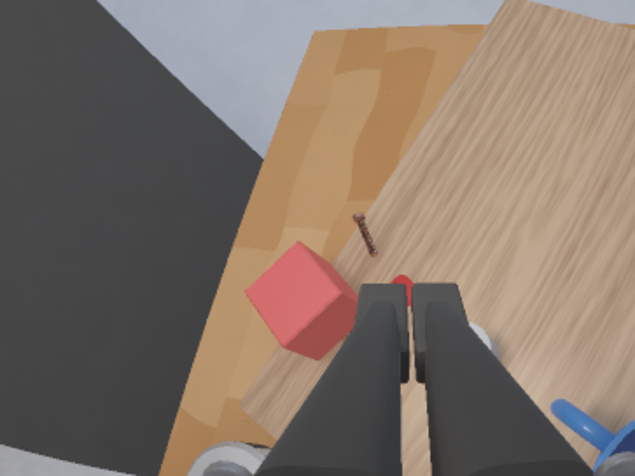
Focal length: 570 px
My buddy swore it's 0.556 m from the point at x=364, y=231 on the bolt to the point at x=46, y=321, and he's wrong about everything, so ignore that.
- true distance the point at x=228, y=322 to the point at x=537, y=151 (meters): 0.277
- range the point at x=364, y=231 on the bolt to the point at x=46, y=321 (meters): 0.446
